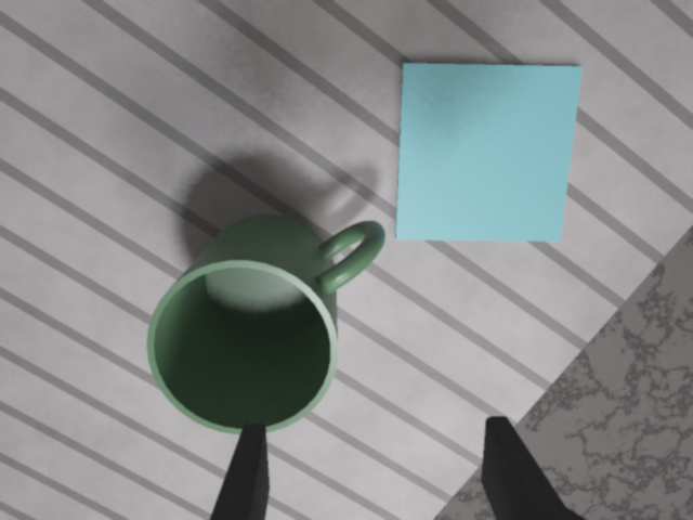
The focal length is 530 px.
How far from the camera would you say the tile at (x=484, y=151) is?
about 11.9 inches
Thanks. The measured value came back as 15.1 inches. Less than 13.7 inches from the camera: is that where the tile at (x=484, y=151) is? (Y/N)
N
